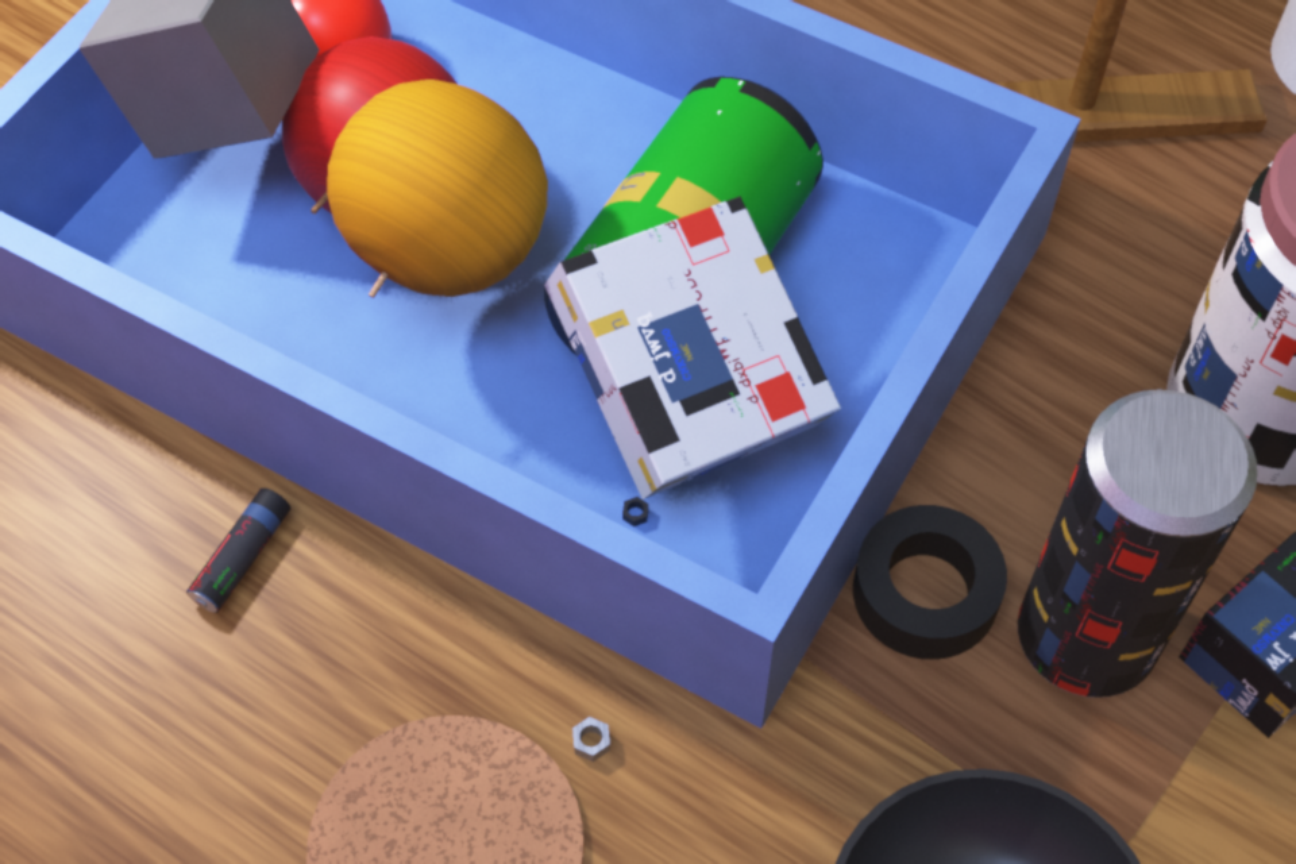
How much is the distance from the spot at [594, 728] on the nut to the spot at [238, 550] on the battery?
6 inches
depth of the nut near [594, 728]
25.7 inches
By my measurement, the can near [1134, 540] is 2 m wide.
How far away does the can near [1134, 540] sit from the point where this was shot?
22.1 inches
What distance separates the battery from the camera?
26.8 inches
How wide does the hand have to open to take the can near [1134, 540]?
Roughly 2 inches. The 2 m figure must have the wrong number or unit.
